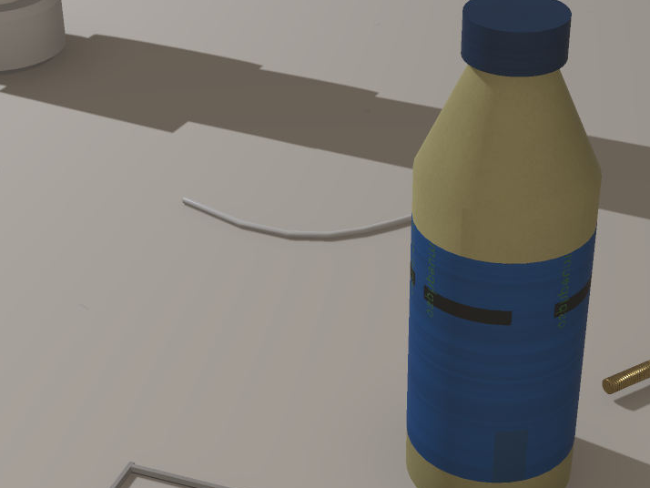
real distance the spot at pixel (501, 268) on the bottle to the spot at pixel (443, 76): 35 cm
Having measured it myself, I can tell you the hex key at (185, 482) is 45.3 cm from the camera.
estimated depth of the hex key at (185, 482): 45.3 cm
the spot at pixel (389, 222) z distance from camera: 59.2 cm
